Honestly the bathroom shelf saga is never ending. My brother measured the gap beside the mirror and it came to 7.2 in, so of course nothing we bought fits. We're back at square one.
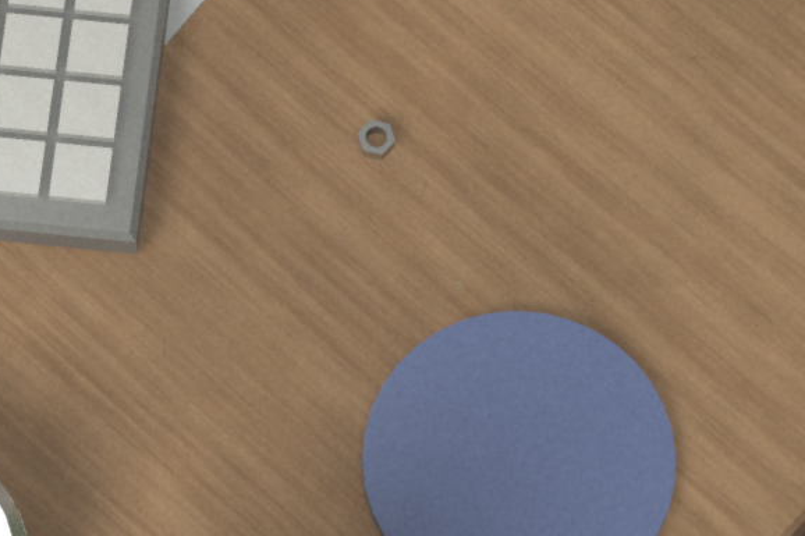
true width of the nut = 0.4 in
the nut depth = 45.1 in
